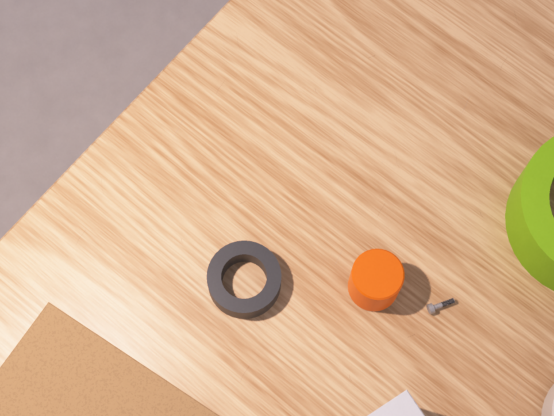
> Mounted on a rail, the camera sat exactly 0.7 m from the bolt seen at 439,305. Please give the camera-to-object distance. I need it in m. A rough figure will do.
0.7 m
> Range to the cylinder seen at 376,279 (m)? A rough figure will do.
approximately 0.67 m
